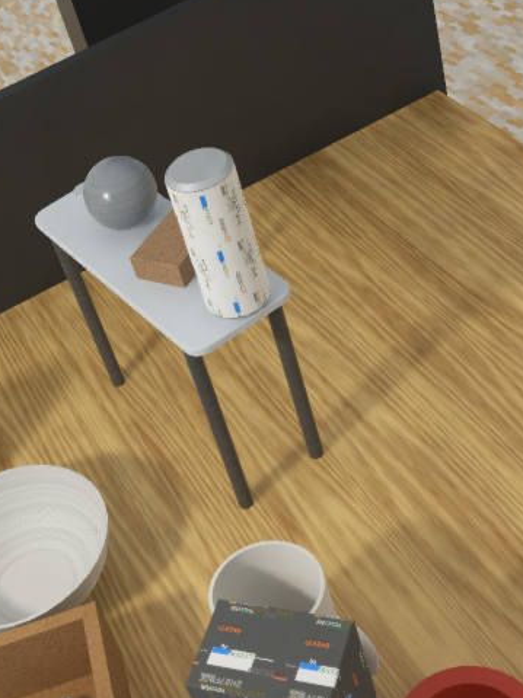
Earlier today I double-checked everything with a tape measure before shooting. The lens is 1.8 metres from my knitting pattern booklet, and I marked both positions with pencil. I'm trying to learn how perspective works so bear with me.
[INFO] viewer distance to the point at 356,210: 1.397 metres
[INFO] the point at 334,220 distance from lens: 1.392 metres
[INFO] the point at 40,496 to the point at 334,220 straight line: 0.486 metres
